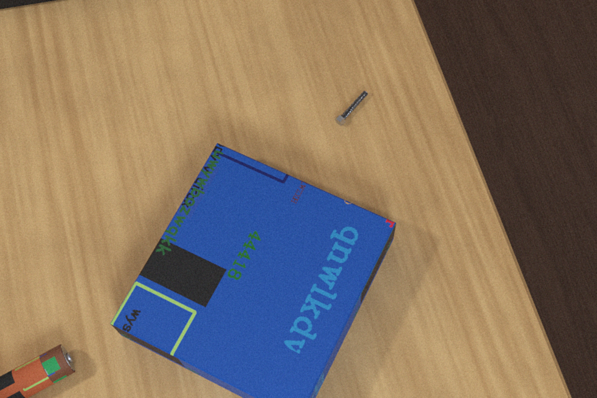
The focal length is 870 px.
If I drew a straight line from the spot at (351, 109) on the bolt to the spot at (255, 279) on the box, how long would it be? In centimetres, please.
10.7 centimetres.
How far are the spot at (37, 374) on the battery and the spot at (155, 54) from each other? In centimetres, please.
17.6 centimetres.
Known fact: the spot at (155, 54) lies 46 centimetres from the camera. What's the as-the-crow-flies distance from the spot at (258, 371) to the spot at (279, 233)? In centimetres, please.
6.3 centimetres.
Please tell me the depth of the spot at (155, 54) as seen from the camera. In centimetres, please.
46 centimetres.
